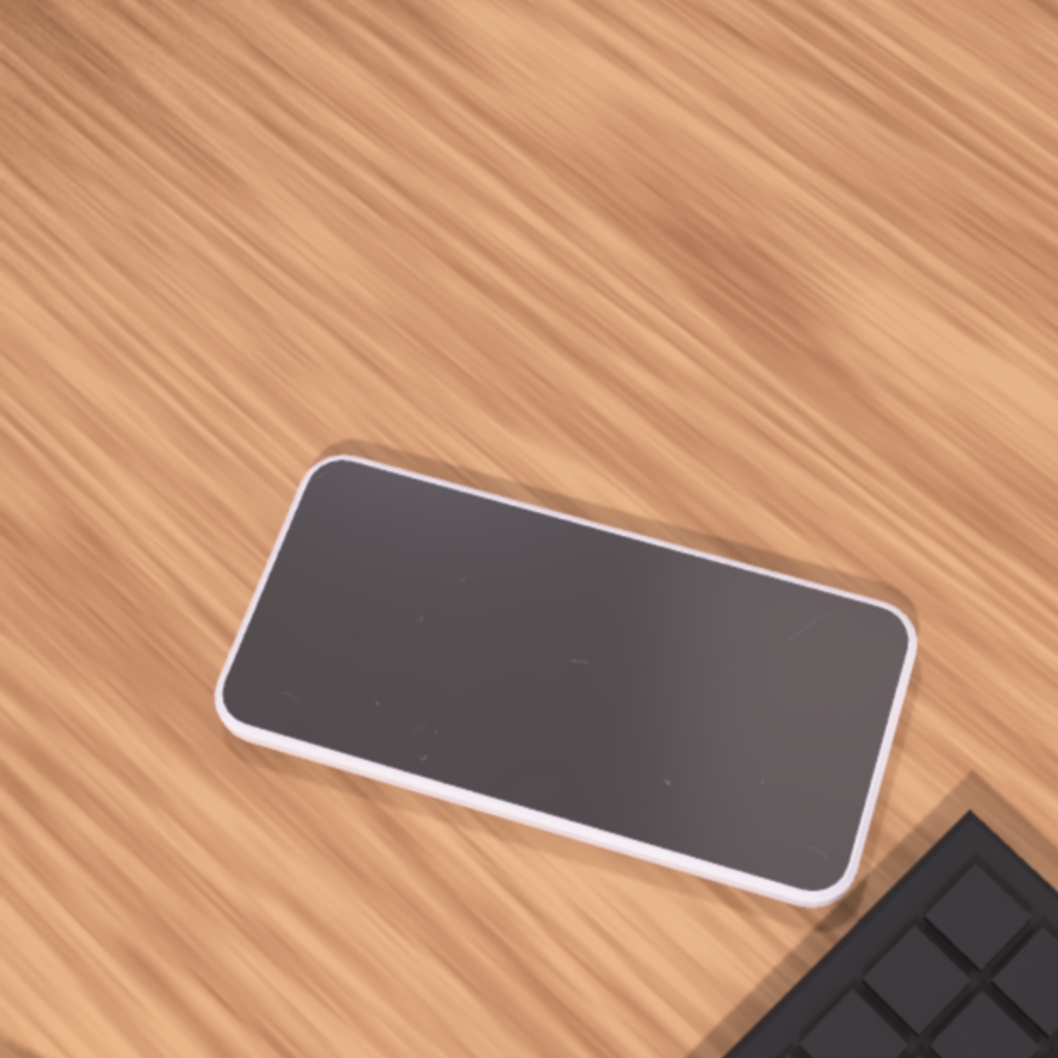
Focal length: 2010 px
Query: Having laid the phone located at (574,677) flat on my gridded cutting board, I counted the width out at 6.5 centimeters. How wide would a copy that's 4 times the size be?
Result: 26 centimeters
